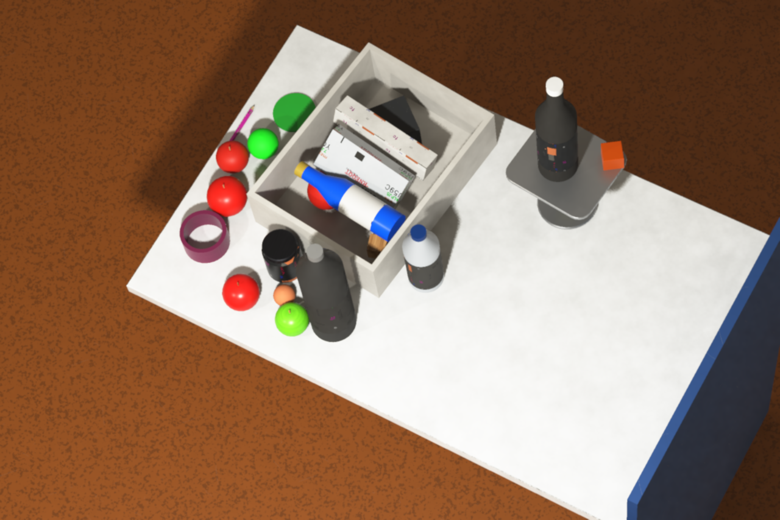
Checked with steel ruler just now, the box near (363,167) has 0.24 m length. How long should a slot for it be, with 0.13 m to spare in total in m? 0.37
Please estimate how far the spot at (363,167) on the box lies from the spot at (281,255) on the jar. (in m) 0.31
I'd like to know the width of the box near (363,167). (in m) 0.1
